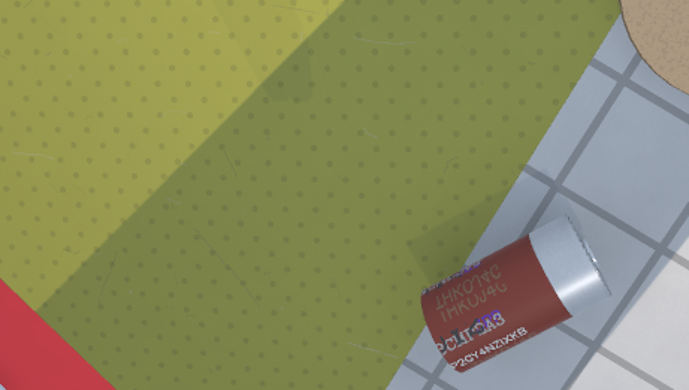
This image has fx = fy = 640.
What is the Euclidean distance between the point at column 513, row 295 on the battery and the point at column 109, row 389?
132.8 cm.
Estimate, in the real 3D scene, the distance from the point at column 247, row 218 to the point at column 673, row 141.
16.8 cm.
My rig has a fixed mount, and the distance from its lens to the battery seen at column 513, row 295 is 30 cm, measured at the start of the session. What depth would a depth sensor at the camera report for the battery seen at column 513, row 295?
30 cm.
